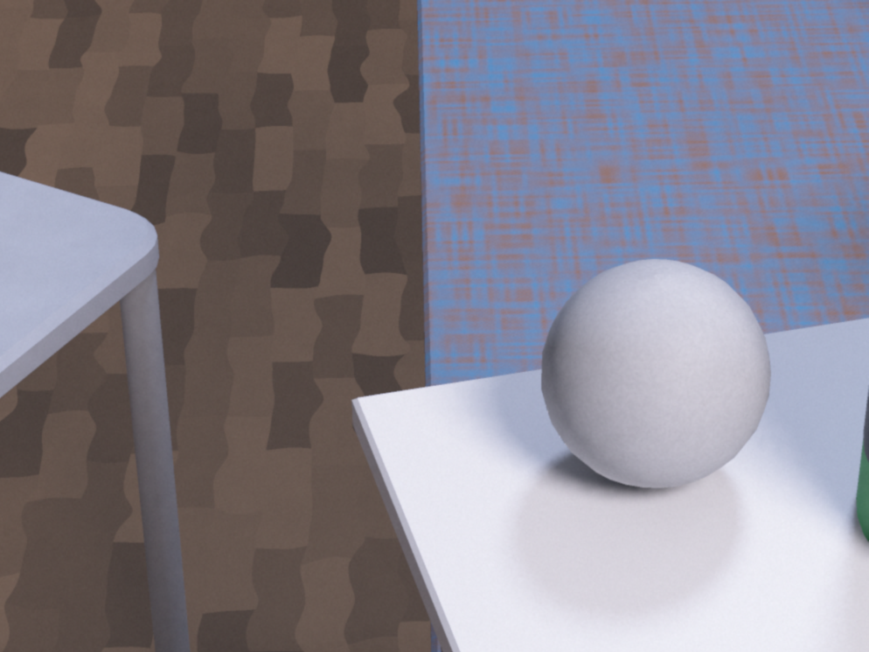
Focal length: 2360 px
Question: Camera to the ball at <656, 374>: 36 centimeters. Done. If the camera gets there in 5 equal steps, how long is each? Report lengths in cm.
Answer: 7.2

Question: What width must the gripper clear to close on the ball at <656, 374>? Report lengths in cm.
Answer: 3.6

